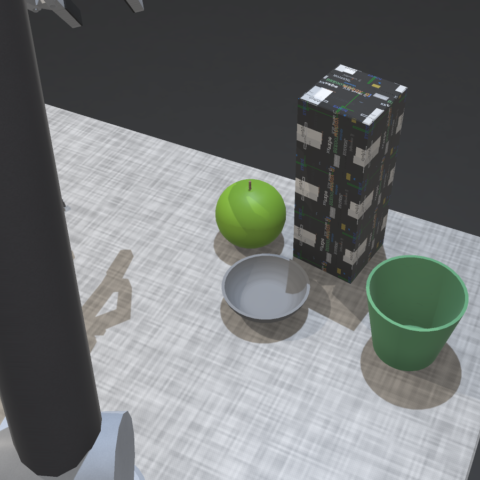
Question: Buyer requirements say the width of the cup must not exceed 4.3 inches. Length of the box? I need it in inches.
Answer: 8.3 inches, roughly.

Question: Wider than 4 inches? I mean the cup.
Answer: nope

